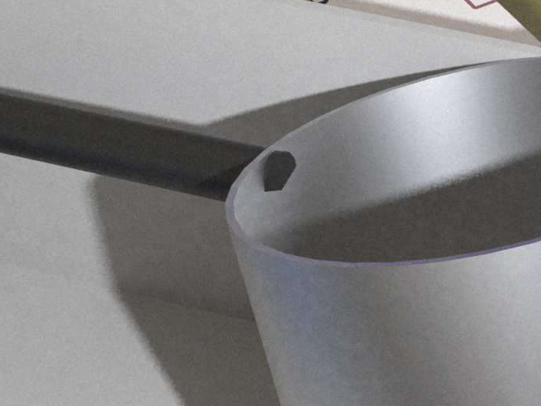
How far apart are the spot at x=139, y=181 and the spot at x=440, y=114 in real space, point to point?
I'd say 11.1 centimetres.
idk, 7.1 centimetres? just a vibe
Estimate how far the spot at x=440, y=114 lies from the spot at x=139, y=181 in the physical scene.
Just about 11.1 centimetres.
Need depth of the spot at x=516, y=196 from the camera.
Roughly 92.9 centimetres.
